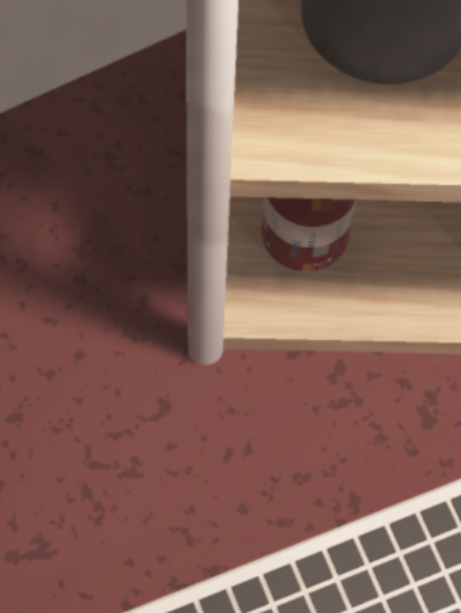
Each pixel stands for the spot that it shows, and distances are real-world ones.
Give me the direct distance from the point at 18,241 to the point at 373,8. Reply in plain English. Around 33.8 cm, point to point.
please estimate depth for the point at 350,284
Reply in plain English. Somewhere near 99.3 cm.
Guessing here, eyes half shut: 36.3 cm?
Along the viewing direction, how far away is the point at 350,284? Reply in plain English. That's 99.3 cm.
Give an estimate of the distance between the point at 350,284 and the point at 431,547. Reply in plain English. roughly 16.3 cm
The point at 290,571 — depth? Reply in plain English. The point at 290,571 sits about 92.4 cm away.
